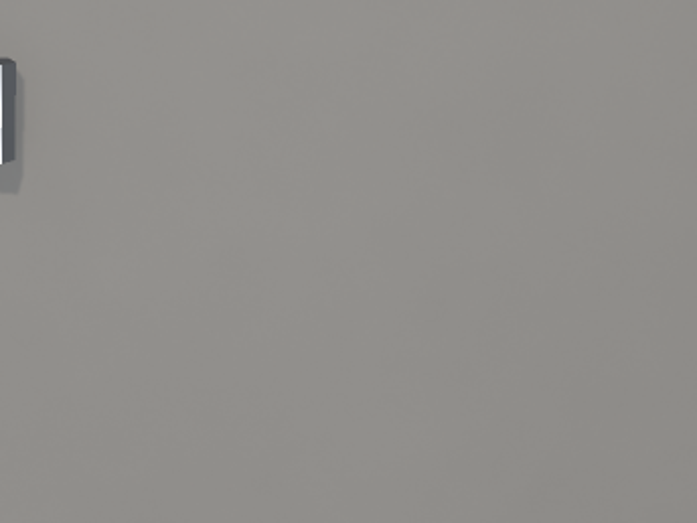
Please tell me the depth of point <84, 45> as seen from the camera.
~0.186 m
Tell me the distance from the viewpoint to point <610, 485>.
~0.23 m
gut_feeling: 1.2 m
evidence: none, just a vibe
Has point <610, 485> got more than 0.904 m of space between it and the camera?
no
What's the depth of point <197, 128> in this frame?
~0.194 m
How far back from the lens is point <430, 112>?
~0.197 m
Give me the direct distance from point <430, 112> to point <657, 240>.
~0.051 m
